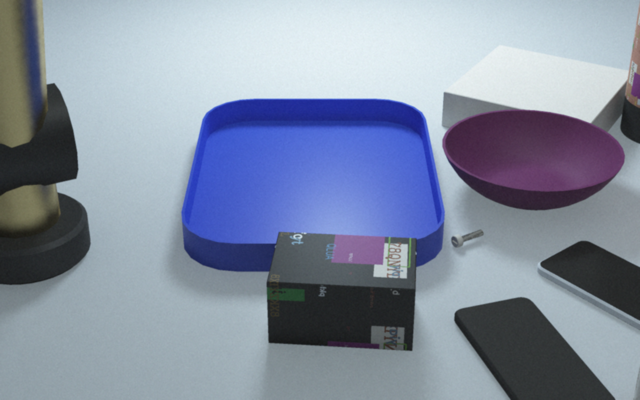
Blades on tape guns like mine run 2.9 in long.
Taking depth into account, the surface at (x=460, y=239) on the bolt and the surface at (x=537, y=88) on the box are 11.3 in apart.
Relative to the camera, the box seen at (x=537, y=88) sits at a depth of 45.4 in.
